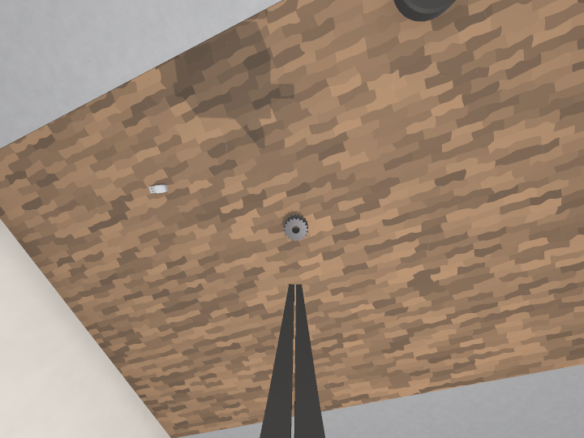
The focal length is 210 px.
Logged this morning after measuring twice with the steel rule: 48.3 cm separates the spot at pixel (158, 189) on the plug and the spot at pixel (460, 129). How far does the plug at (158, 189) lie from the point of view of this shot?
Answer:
approximately 35.7 cm
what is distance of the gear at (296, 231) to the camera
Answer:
approximately 35.8 cm
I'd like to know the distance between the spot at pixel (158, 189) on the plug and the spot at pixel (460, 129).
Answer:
48.3 cm
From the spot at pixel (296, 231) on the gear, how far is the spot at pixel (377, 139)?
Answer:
approximately 19.2 cm
